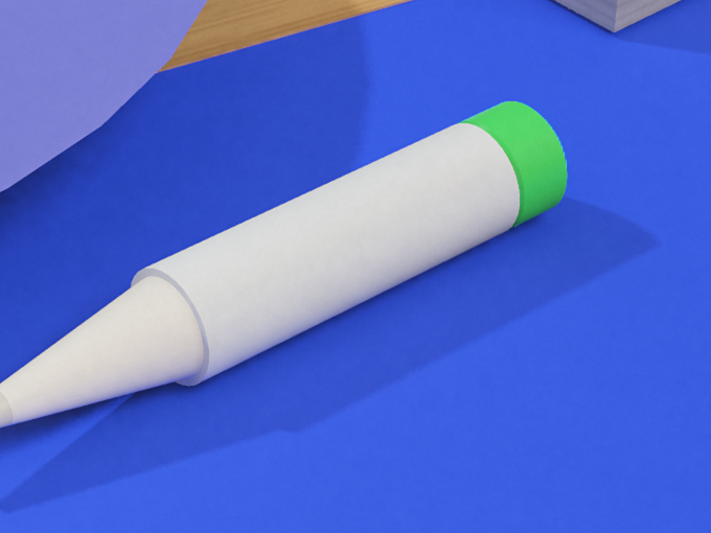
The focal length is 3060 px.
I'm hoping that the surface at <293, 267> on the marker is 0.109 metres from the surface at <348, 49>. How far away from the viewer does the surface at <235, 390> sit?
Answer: The depth is 0.424 metres.
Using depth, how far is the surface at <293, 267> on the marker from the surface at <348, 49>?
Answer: Just about 0.084 metres.
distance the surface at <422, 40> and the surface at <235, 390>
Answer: Approximately 0.099 metres.
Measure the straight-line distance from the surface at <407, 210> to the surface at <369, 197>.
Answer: They're about 0.006 metres apart.
